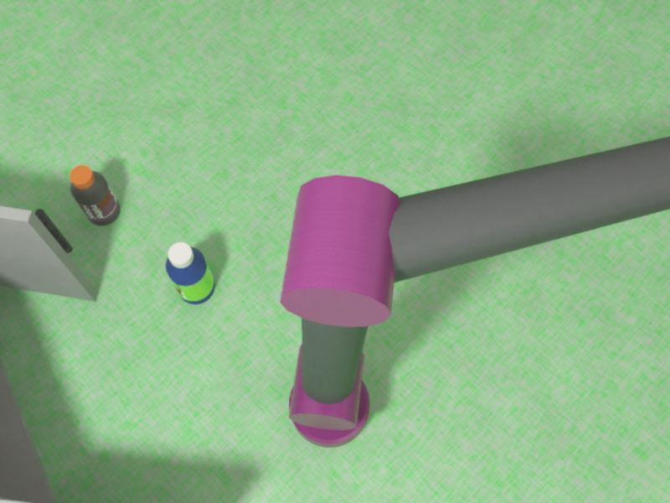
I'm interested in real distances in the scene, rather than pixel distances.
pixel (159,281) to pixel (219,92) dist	323 mm.
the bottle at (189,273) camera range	1062 mm.
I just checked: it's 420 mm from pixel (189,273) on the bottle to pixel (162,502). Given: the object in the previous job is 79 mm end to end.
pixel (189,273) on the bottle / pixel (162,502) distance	420 mm.
